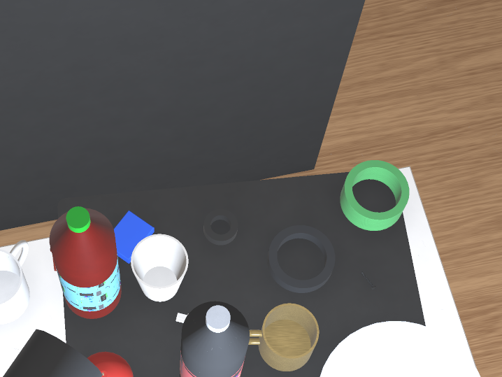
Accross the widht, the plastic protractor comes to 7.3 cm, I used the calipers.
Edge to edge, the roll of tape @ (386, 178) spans 10 cm.
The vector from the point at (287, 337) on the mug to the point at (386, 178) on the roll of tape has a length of 30 cm.
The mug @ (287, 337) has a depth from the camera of 166 cm.
